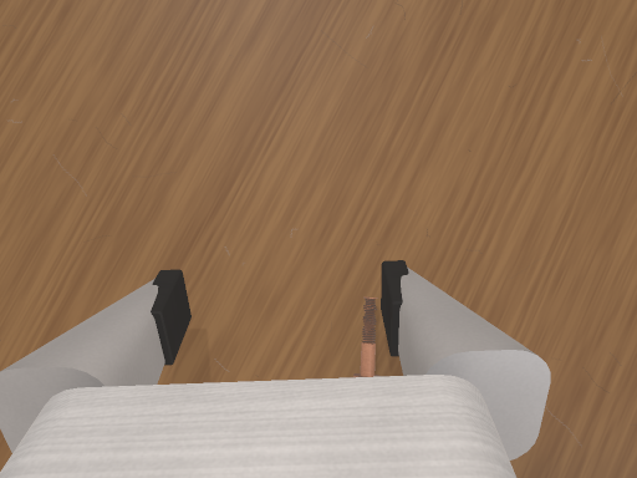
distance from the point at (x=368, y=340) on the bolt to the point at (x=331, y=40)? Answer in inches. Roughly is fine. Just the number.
4
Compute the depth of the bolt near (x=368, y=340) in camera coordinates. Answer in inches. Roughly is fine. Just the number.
6
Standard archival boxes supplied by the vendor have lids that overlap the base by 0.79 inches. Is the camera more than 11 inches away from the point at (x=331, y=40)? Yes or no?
no
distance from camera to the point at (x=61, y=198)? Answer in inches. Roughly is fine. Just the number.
7
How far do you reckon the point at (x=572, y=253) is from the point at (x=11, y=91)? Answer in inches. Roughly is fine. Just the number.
8
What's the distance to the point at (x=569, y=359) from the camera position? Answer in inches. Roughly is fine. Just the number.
6
